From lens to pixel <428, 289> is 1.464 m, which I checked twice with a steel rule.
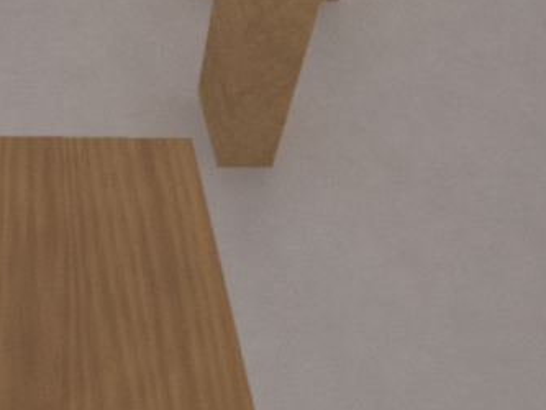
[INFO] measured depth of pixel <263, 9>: 1.343 m
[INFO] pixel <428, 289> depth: 1.464 m
